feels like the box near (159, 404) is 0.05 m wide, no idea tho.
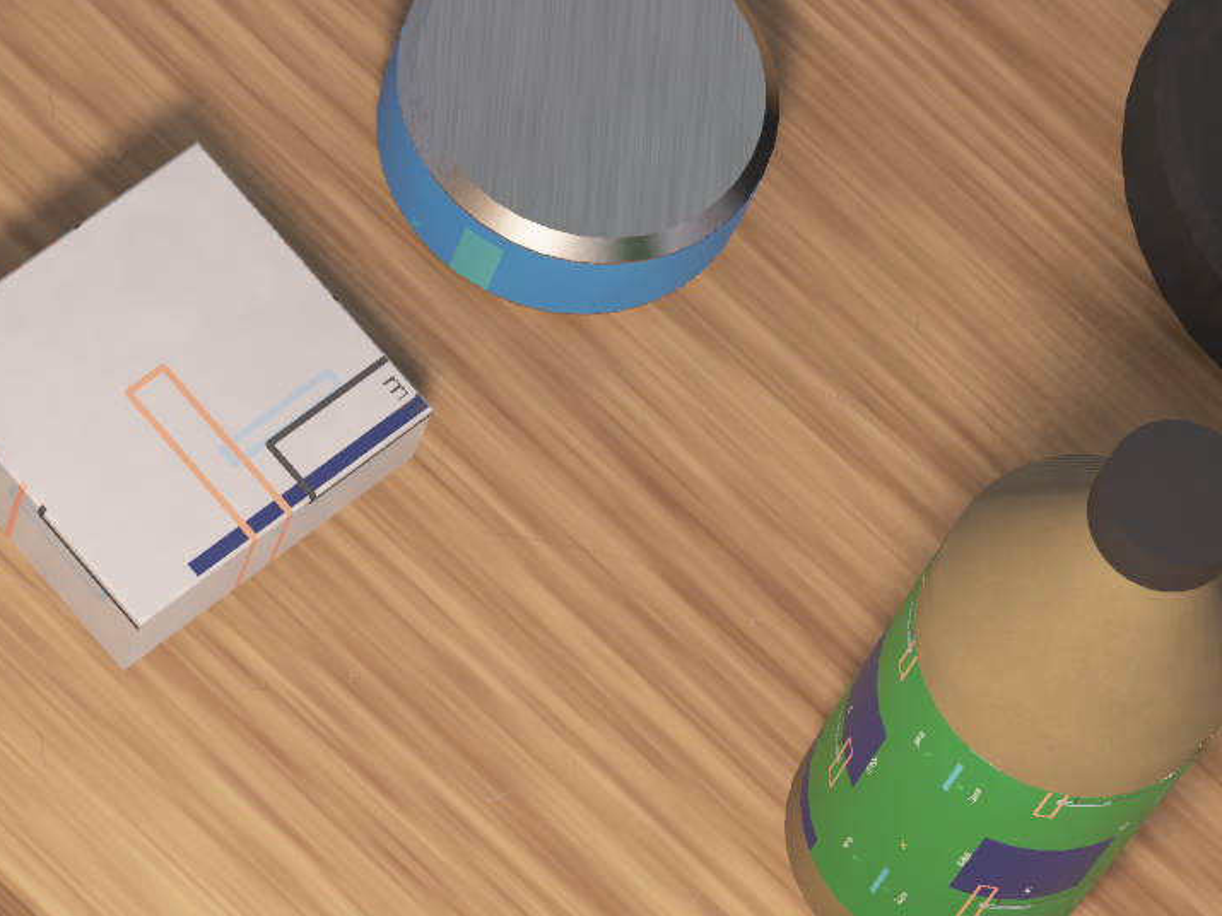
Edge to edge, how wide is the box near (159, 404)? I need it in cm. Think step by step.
Depth ≈ 139.7 cm
Opposite edges: (4, 533), (309, 271)
Apparent span = √((309 - 4)² + (533 - 271)²) = 402 px
Focal length ≈ 6570 px
Physical span = depth × apparent span / focal length = 139.7 × 402 / 6570 = 8.5 cm
